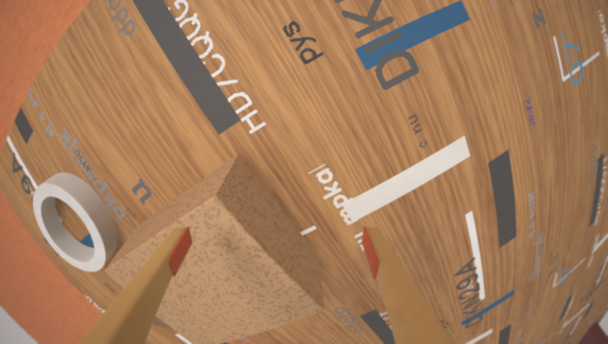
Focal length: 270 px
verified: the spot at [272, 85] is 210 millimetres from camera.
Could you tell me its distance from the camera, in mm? 210 millimetres
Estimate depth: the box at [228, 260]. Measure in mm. 184 millimetres
